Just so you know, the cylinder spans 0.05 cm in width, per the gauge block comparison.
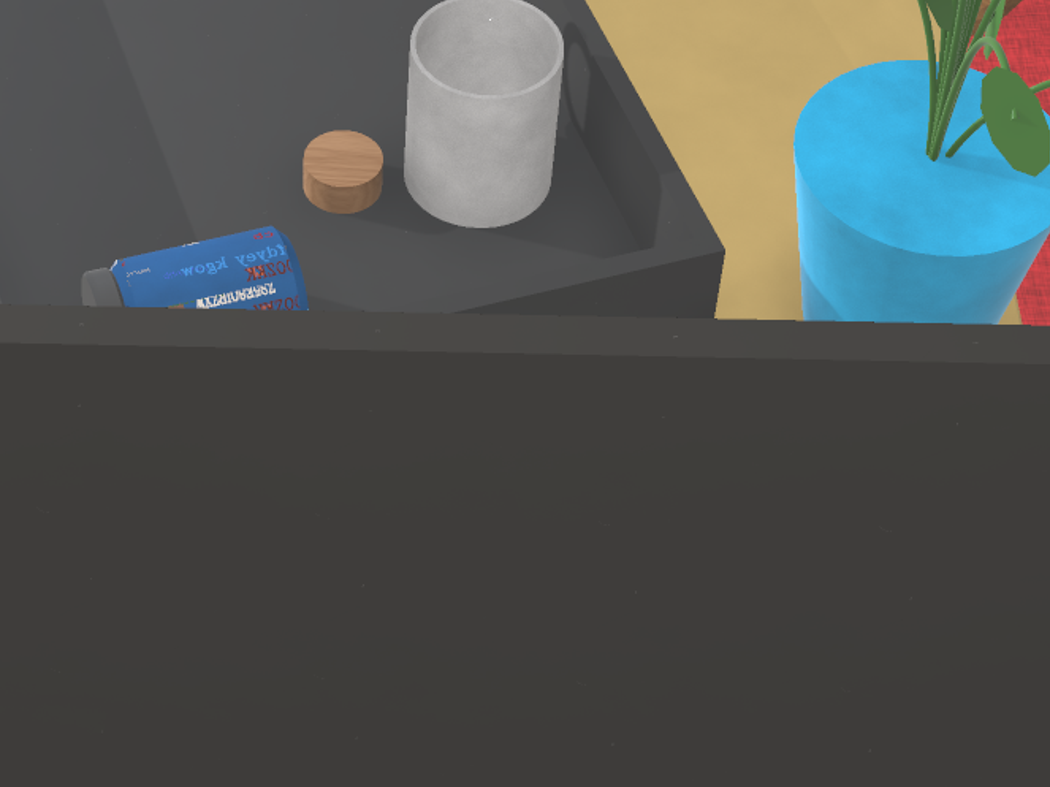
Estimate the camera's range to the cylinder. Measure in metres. approximately 1.71 m
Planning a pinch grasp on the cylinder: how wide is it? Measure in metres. I think there's been a mix-up: it looks like 0.05 m, not 0.05 cm.
